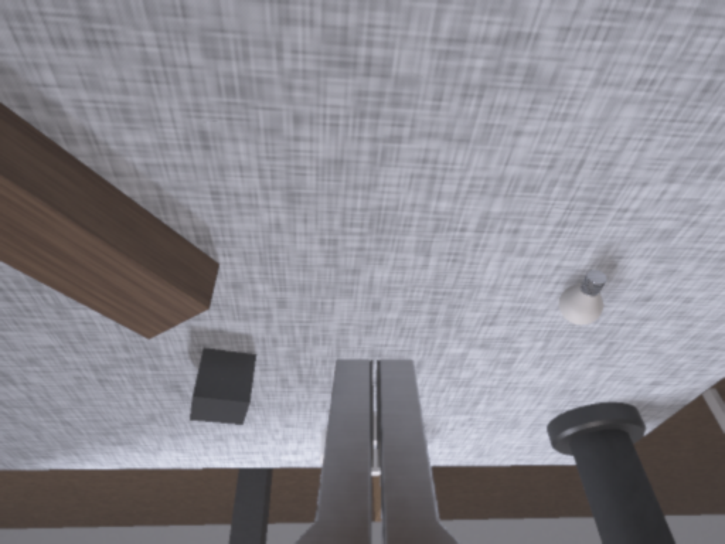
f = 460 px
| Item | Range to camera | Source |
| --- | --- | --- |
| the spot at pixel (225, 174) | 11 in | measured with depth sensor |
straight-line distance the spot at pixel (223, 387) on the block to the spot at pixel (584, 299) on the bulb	12 in
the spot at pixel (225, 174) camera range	11 in
